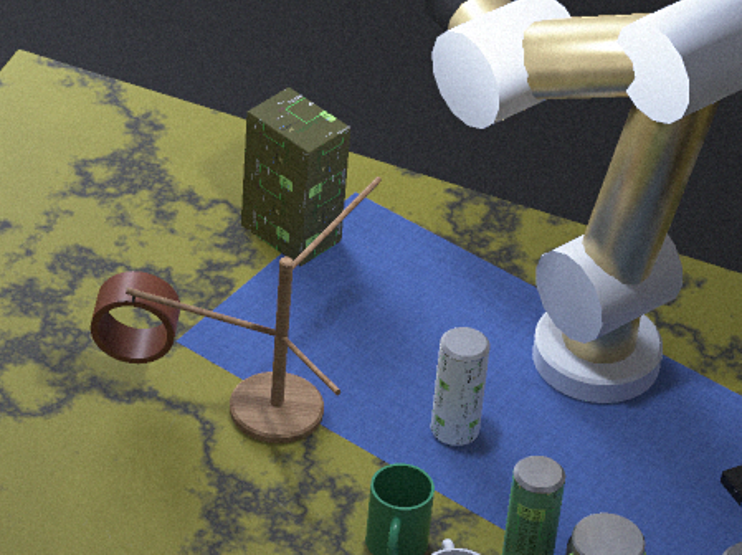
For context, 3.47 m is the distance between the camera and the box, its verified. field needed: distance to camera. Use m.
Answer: 3.47 m
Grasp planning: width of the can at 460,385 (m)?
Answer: 0.05 m
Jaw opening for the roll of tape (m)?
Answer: 0.09 m
